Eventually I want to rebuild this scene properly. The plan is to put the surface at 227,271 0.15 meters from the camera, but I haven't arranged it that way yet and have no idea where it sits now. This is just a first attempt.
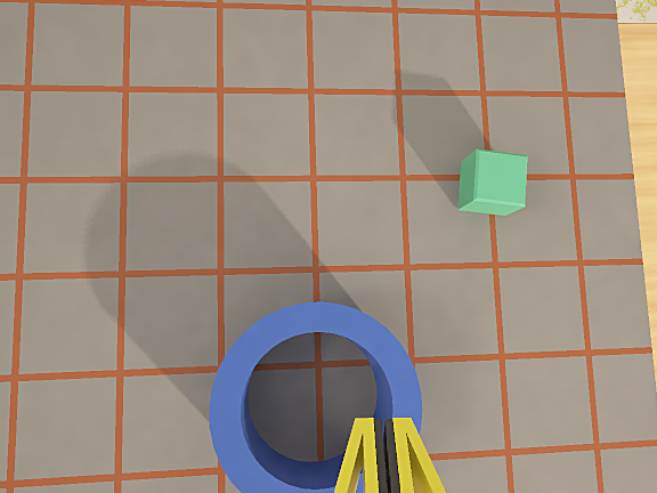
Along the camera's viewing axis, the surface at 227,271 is 0.31 meters out.
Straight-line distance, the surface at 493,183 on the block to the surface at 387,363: 0.12 meters.
